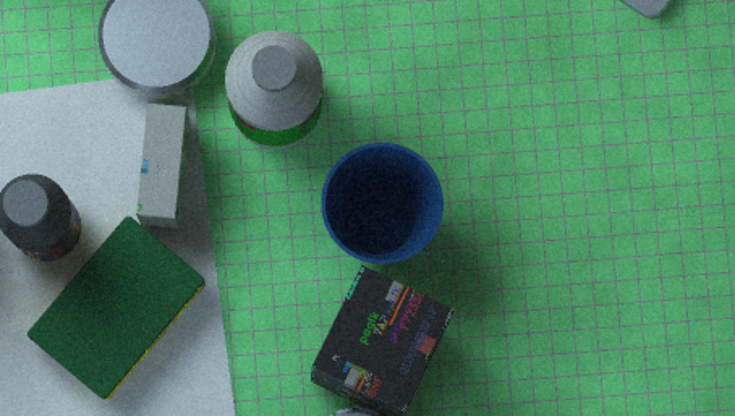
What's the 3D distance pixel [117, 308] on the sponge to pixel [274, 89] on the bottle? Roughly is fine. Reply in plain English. The 3D distance between pixel [117, 308] on the sponge and pixel [274, 89] on the bottle comes to 0.2 metres.
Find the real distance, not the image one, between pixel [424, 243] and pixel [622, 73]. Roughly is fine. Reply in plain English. Between pixel [424, 243] and pixel [622, 73], the distance is 0.2 metres.
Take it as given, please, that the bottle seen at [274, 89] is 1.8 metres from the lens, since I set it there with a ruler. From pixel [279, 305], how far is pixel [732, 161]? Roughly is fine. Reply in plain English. The straight-line distance between pixel [279, 305] and pixel [732, 161] is 0.3 metres.
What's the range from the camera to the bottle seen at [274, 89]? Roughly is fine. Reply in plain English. The bottle seen at [274, 89] is at a depth of 1.8 metres.
